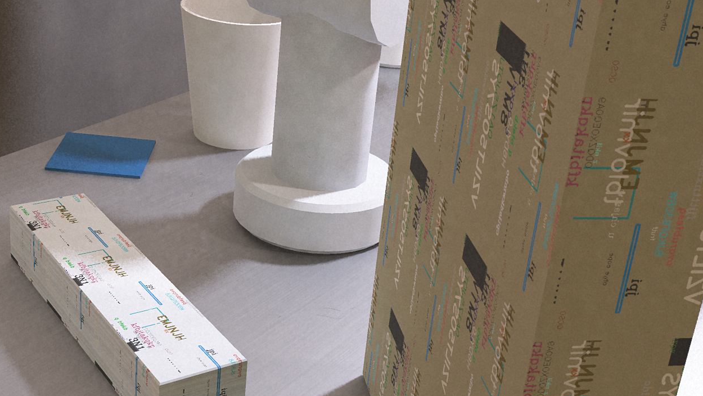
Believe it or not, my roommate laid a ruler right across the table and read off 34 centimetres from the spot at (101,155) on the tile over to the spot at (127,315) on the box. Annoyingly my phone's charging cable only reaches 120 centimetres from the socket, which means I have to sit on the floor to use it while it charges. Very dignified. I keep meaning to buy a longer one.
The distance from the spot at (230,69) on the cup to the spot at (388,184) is 37 centimetres.
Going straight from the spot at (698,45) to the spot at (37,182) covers 67 centimetres.
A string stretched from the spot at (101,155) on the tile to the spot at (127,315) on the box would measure 34 centimetres.
